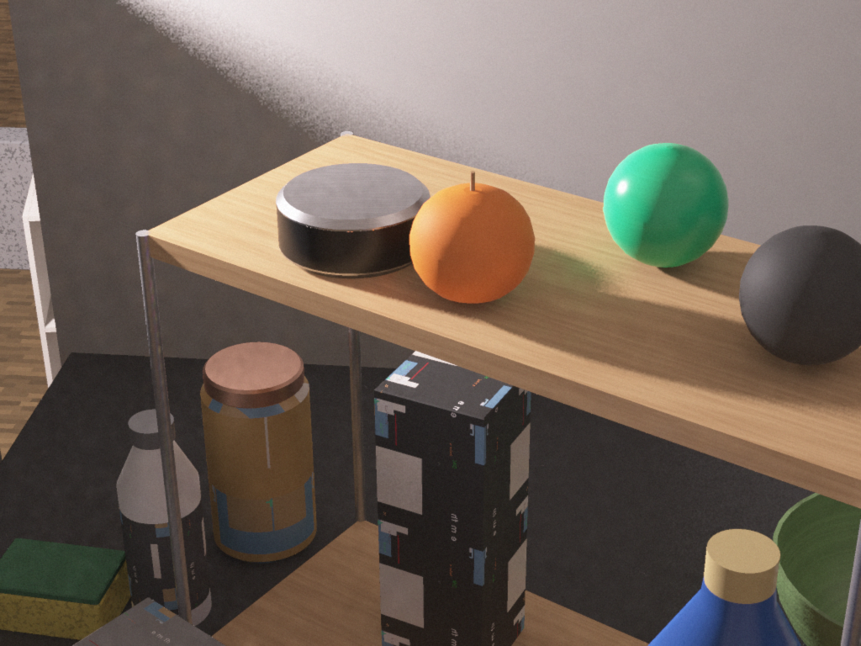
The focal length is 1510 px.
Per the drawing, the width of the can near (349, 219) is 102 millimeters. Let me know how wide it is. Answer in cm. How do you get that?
Real size = 10.2 cm, as given
Answer: 10.2 cm
